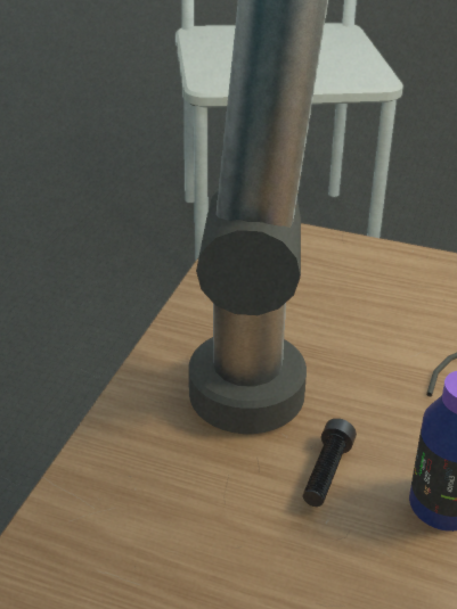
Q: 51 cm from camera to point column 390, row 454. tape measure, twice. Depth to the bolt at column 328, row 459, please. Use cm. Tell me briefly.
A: 48.6 centimeters.
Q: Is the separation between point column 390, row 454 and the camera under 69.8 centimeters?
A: Yes
